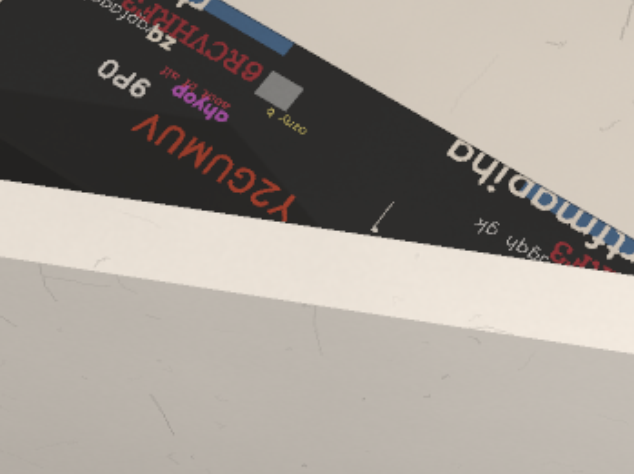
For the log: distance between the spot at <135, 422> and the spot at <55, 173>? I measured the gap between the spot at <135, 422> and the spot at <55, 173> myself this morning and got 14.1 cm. 14.1 cm
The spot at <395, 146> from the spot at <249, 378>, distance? 15.7 cm
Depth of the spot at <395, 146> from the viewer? 42 cm
